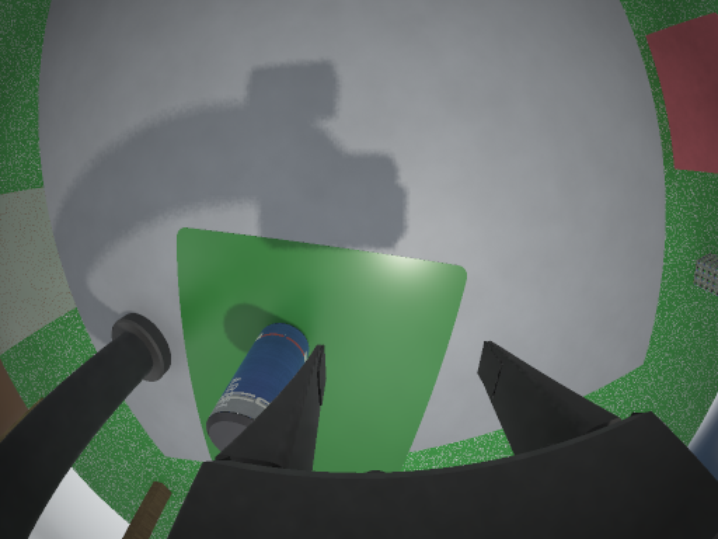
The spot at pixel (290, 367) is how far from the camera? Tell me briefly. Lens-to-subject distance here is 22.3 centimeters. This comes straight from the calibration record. 22.3 centimeters from the camera.
